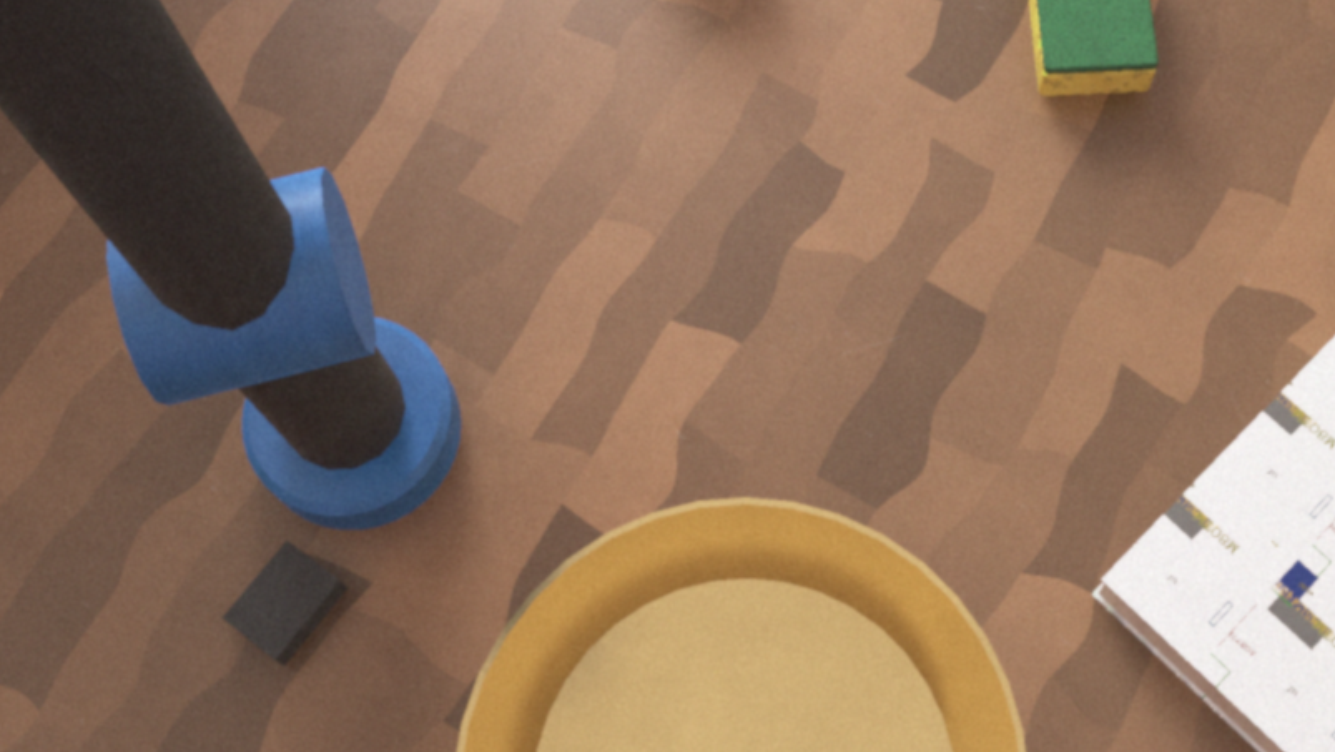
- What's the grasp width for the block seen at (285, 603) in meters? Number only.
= 0.043
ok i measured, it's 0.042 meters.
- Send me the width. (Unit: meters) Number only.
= 0.042
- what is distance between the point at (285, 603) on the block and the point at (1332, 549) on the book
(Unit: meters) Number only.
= 0.458
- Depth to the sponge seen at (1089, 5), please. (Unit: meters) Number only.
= 0.914
